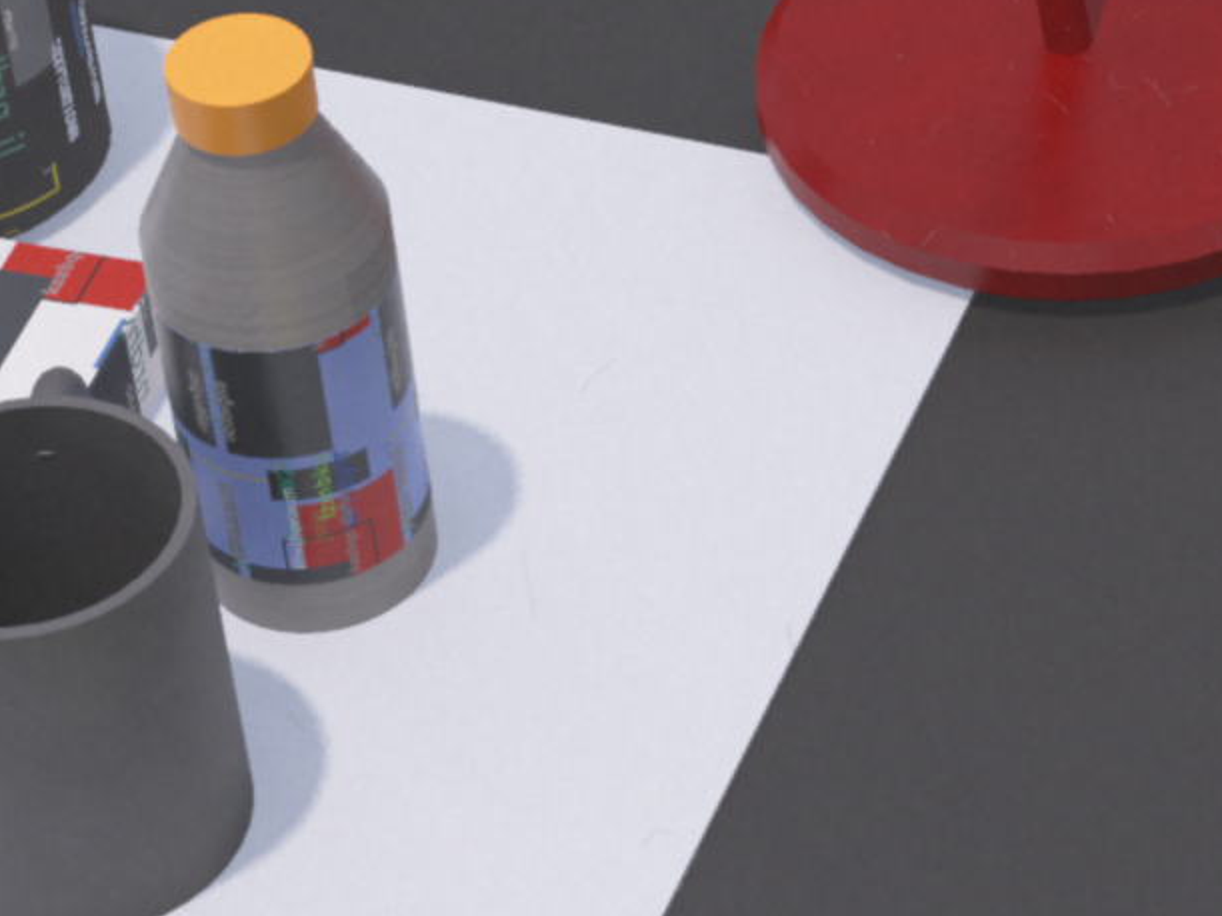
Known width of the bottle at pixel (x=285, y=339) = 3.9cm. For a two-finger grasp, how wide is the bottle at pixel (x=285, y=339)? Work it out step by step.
Physical size: about 3.9 cm (your figure)
No estimate is needed, so the answer is 3.9 cm.
